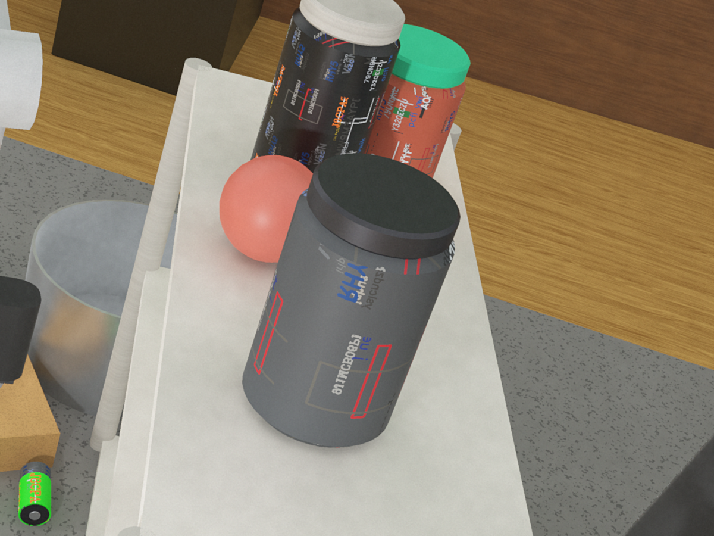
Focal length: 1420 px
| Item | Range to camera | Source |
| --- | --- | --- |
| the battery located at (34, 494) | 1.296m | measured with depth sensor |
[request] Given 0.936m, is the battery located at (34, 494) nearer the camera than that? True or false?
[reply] False.
